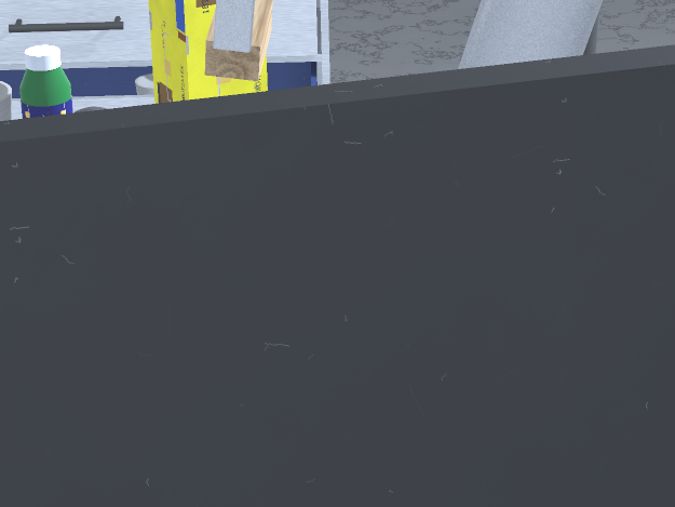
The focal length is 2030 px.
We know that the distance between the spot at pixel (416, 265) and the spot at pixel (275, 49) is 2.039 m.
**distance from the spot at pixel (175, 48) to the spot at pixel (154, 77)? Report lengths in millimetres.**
Approximately 62 mm

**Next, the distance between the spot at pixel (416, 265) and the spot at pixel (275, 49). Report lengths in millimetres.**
2039 mm

